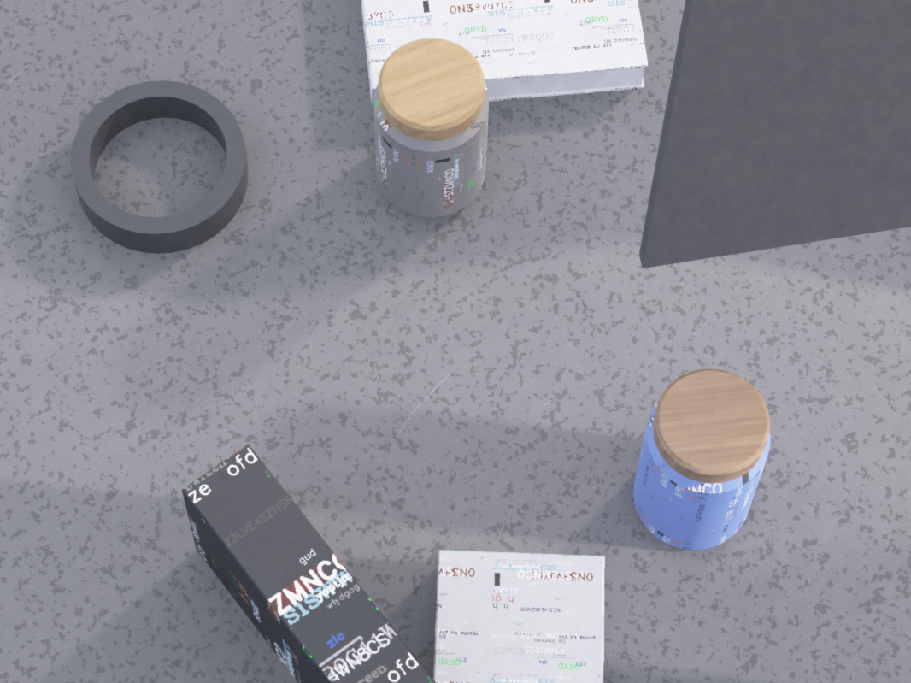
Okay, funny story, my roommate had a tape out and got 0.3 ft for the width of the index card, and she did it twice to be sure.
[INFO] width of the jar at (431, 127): 0.2 ft.
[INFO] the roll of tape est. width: 0.3 ft.
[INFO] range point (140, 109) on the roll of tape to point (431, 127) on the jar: 0.6 ft.
